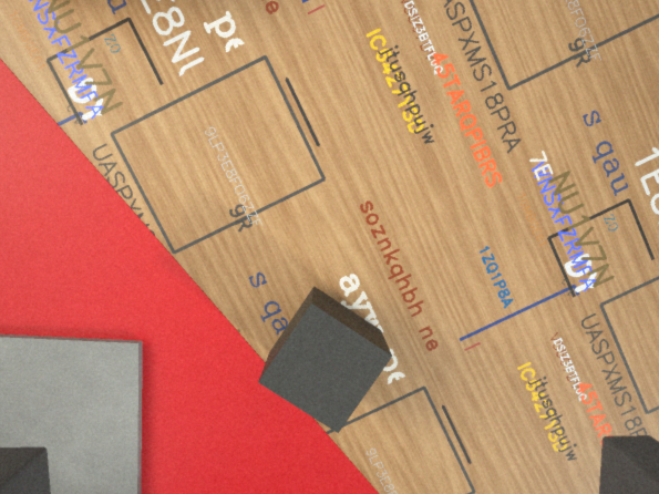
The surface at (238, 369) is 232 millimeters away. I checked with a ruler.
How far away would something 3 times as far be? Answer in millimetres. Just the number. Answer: 696
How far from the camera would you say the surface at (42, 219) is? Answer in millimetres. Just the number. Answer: 224
